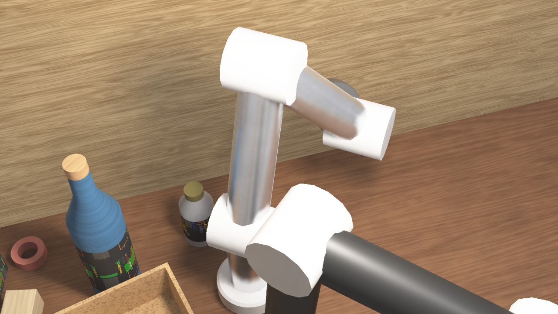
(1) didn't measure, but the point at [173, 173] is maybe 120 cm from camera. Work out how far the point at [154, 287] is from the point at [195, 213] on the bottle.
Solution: 12.7 cm
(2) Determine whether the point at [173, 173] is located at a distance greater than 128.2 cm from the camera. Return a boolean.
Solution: true
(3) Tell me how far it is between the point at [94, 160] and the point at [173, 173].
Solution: 18.2 cm
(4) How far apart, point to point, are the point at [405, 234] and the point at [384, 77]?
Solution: 47.2 cm
